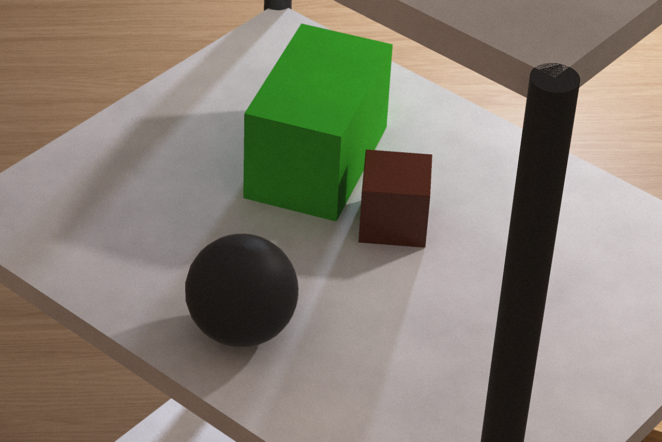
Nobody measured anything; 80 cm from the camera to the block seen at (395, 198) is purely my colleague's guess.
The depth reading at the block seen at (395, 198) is 98 cm.
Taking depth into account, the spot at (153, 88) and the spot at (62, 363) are 30.9 cm apart.
